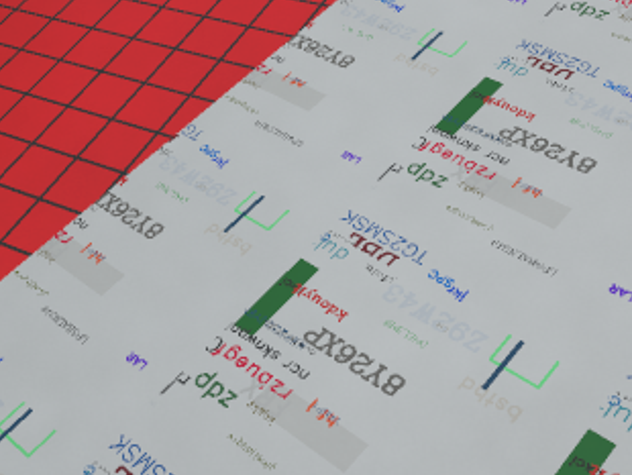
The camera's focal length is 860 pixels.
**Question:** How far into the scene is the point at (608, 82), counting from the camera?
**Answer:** Looks like 20.8 cm.

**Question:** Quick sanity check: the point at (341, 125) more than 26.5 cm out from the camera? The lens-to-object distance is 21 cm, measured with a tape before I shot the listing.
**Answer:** No

